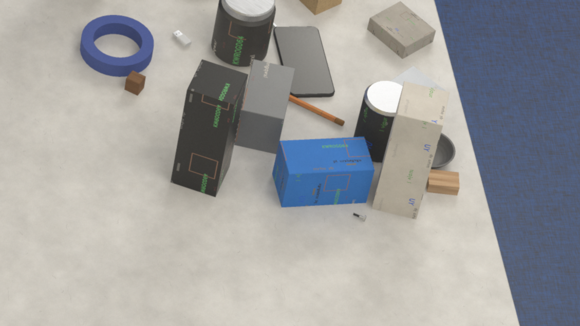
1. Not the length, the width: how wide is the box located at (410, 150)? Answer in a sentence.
Measured across, the box located at (410, 150) comes to 0.07 meters.
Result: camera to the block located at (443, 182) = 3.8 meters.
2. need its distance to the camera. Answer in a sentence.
The block located at (443, 182) has a depth from the camera of 3.8 meters.
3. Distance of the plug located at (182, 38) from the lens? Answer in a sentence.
The depth of the plug located at (182, 38) is 3.93 meters.
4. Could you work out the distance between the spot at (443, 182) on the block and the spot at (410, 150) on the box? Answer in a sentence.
Measured in 3D, the distance from the spot at (443, 182) on the block to the spot at (410, 150) on the box is 0.15 meters.
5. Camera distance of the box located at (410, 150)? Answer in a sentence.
The box located at (410, 150) sits 3.66 meters from the camera.
